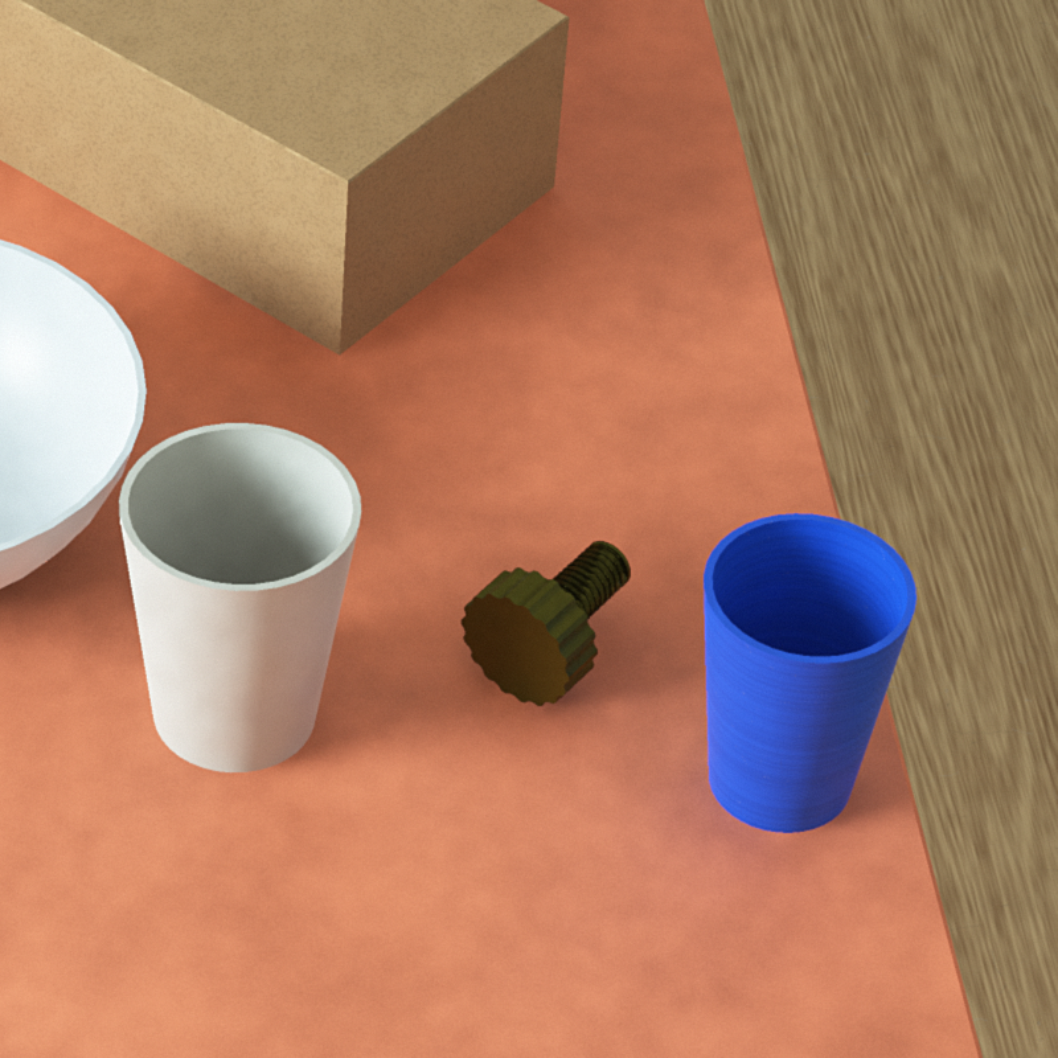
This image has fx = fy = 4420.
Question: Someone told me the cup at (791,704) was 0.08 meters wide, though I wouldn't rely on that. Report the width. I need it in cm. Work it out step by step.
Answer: Depth ≈ 150.7 cm
Edge pixels: (706, 673), (892, 673)
Apparent size = 892 - 706 = 186 px
Real size = depth * apparent size / focal length = 150.7 * 186 / 4420 = 6.3 cm
